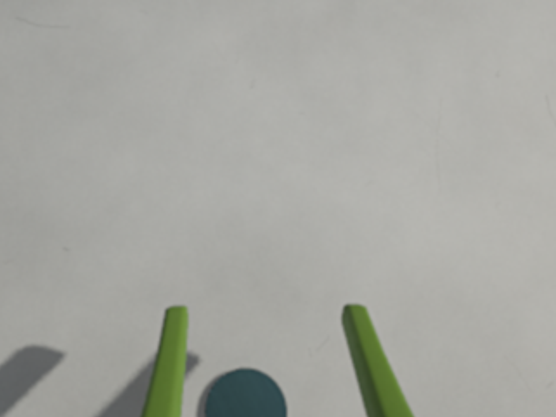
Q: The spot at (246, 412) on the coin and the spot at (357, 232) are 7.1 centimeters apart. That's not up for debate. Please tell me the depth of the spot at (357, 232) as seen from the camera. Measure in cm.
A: About 17 centimeters.
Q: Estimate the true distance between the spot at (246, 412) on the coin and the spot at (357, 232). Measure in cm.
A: 7.1 centimeters.
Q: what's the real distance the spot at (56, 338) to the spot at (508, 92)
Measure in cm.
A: About 19.1 centimeters.
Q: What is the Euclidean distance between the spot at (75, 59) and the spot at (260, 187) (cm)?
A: About 8.5 centimeters.
